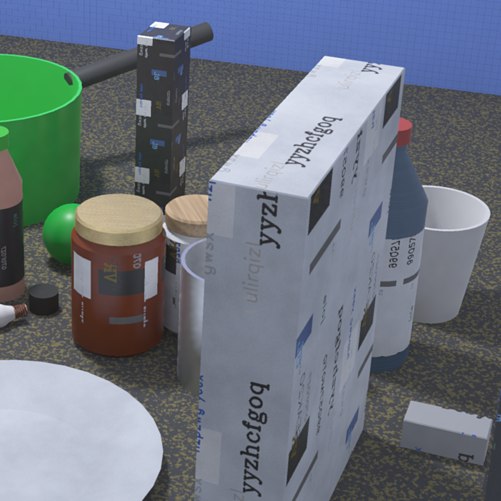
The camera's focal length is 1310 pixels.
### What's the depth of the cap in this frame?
In camera coordinates, the cap has a depth of 113.5 cm.

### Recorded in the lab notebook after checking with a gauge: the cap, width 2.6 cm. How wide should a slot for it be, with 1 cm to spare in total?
Going by the figure you gave, it's 3.6 cm.

